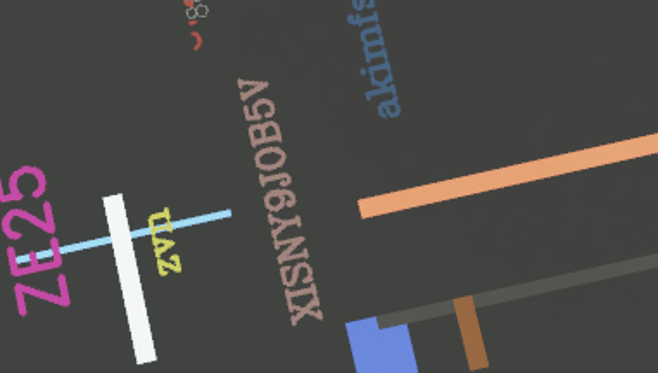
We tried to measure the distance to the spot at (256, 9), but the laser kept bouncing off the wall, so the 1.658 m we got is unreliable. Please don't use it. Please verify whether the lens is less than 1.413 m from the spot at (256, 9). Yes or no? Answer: yes
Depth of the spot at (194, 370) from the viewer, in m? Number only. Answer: 0.496
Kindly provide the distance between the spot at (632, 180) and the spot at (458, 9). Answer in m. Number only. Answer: 0.032
